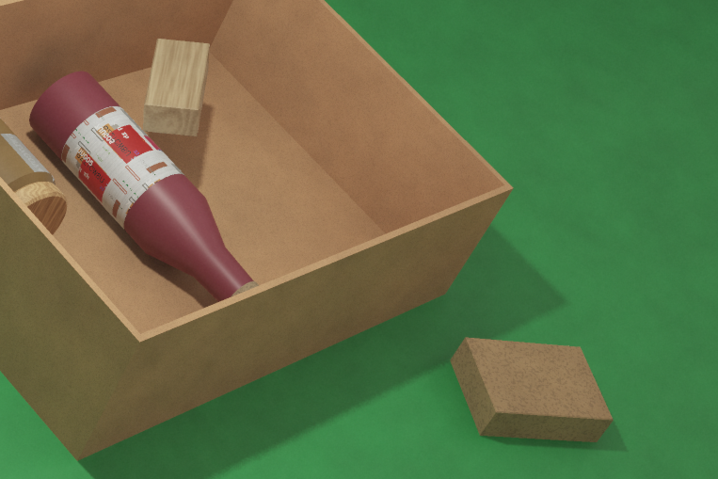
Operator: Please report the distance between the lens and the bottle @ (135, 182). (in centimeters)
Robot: 157 centimetres
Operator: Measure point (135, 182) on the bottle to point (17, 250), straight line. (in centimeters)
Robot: 18 centimetres
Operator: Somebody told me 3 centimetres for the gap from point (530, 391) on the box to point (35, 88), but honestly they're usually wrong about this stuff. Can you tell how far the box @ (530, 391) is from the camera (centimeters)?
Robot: 163 centimetres
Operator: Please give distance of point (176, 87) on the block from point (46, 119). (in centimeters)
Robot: 10 centimetres
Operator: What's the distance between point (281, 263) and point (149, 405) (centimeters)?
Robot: 24 centimetres
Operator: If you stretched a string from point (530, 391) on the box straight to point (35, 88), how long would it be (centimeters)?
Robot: 44 centimetres
